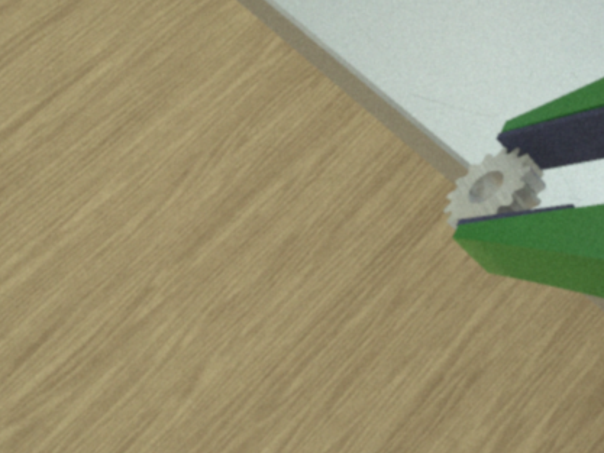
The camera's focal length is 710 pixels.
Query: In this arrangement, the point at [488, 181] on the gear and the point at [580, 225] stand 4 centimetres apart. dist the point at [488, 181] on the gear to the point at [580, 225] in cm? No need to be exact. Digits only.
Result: 4
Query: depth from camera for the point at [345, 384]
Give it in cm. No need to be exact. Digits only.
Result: 75
